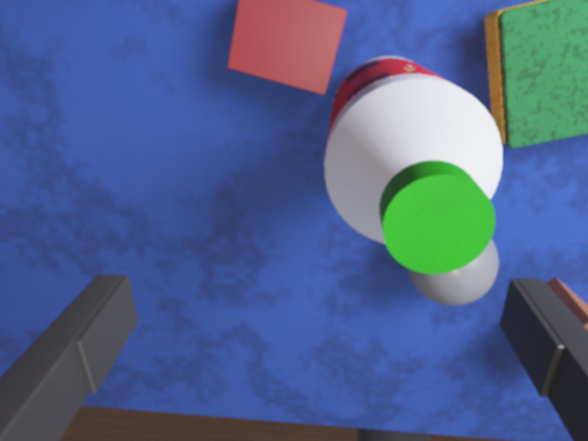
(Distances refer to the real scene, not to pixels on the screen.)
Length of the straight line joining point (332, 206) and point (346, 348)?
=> 12.6 centimeters
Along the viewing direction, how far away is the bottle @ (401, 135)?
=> 12.9 centimeters.
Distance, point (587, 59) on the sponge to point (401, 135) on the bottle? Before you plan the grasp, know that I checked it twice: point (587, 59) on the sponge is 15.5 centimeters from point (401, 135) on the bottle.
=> 15.5 centimeters, as you mentioned.
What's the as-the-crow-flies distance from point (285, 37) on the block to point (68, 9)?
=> I get 14.2 centimeters.
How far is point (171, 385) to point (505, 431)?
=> Straight line: 30.5 centimeters.
